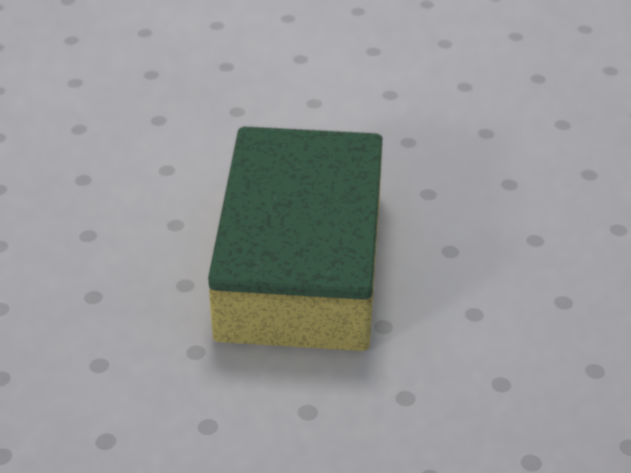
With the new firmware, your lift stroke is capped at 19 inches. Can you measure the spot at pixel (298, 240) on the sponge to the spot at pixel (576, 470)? 5.1 inches
